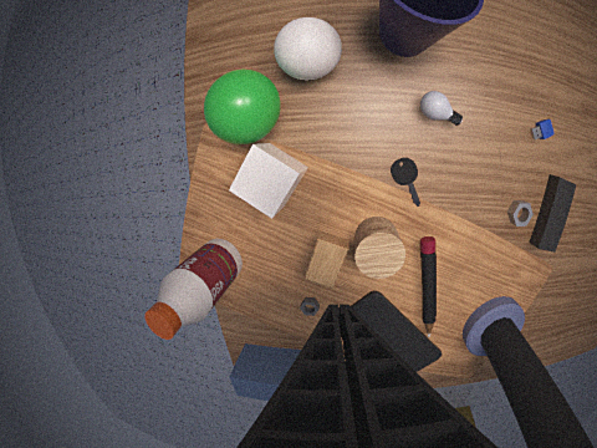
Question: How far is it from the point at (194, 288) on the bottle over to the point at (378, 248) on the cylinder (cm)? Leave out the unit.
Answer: 16

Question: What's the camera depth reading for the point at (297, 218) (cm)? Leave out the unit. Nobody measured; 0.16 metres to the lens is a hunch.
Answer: 26.4

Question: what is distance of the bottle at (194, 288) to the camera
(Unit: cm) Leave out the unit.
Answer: 20.8

